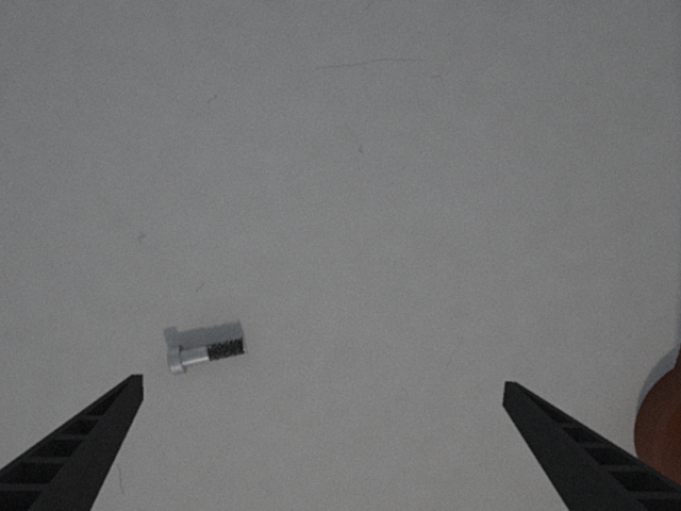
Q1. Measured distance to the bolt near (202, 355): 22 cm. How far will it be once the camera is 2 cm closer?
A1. 20 cm

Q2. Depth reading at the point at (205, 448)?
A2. 24 cm

